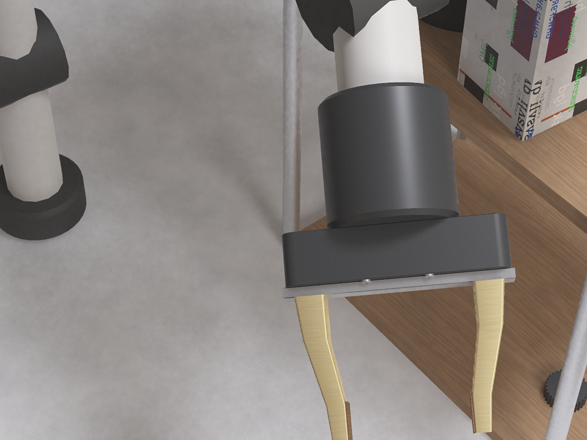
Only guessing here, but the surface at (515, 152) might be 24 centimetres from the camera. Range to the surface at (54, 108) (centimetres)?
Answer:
132.6
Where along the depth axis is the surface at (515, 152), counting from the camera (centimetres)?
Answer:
88.1
